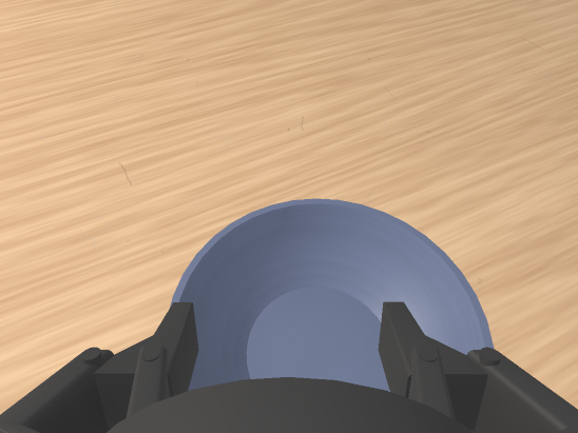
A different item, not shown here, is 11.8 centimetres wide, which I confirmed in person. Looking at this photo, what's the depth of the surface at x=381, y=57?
32.8 centimetres
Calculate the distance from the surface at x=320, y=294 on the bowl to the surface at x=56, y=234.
14.2 centimetres
